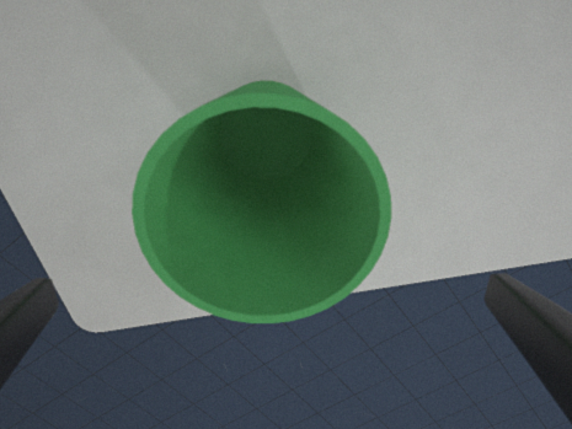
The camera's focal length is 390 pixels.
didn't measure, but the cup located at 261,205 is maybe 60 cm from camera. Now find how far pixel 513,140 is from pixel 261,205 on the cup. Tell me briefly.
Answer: Around 12 cm, point to point.
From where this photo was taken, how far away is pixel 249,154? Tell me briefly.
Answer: Roughly 17.7 cm from the viewpoint.
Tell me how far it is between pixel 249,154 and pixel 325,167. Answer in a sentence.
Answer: They're about 4.1 cm apart.
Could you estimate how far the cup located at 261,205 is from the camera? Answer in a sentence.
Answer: Its depth is about 16.3 cm.
